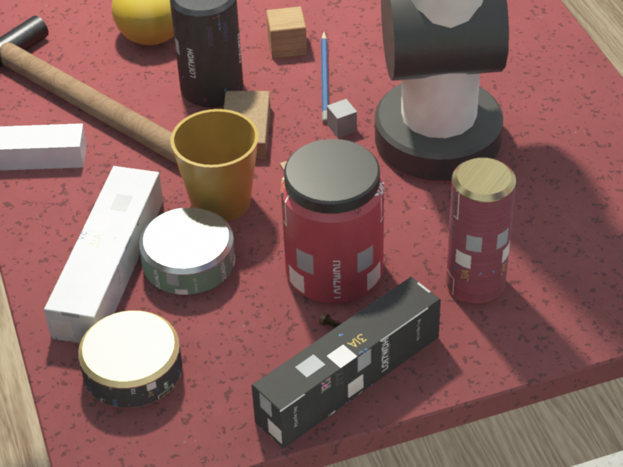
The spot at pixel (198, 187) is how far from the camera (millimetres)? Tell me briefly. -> The spot at pixel (198, 187) sits 1301 mm from the camera.
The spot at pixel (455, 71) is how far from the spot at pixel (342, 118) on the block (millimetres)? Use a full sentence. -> A string stretched from the spot at pixel (342, 118) on the block to the spot at pixel (455, 71) would measure 151 mm.
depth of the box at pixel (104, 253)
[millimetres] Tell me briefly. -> The box at pixel (104, 253) sits 1259 mm from the camera.
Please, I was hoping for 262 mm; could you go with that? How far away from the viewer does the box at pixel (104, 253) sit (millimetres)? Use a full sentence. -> The camera depth at the box at pixel (104, 253) is 1259 mm.
